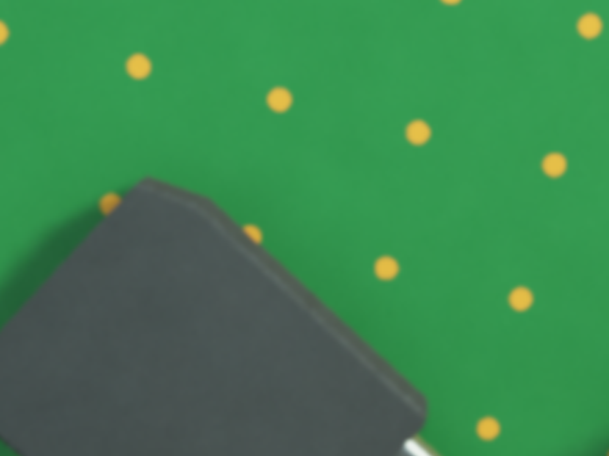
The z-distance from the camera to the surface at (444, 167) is 15.1 centimeters.
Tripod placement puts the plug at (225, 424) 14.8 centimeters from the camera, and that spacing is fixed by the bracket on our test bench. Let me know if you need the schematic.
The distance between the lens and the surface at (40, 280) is 15.5 centimeters.
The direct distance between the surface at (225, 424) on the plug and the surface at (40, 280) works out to 2.5 centimeters.
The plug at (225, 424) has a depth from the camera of 14.8 centimeters.
